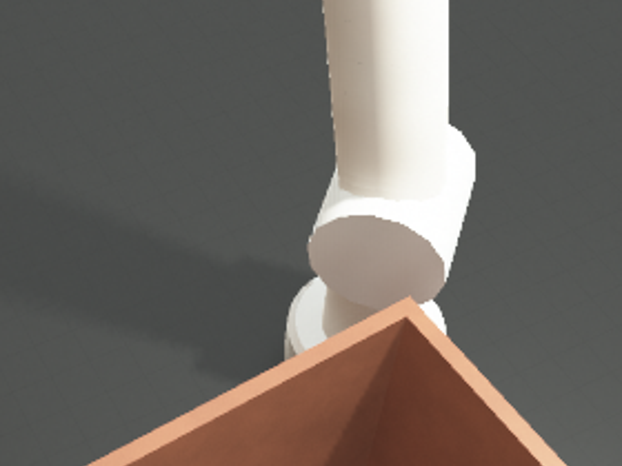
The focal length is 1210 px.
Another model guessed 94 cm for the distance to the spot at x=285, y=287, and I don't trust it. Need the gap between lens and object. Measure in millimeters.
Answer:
722
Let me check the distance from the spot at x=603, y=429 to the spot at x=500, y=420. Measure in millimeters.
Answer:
225
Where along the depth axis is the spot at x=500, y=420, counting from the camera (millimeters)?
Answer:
473
